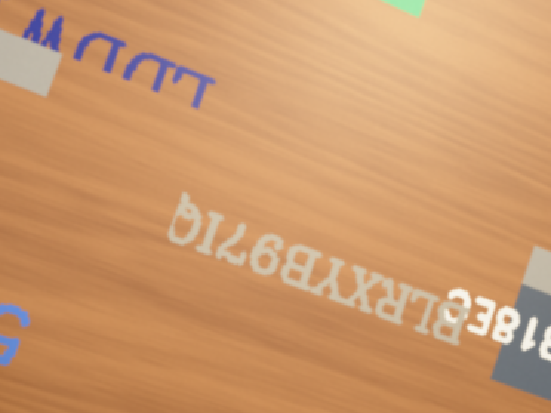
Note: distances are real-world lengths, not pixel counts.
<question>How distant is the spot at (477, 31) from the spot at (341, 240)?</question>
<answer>Estimated: 58 millimetres.</answer>
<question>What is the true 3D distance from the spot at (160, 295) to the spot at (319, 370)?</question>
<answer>Approximately 39 millimetres.</answer>
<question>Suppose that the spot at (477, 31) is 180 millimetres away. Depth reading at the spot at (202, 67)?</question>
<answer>160 millimetres.</answer>
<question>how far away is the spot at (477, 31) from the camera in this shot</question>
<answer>No need to estimate: it's 180 millimetres.</answer>
